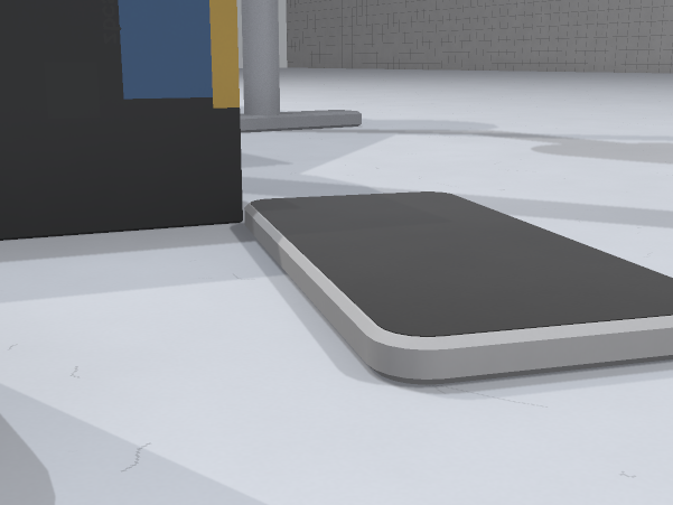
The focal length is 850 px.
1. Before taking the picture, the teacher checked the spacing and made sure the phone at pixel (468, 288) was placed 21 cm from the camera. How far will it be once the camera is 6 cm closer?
15 cm
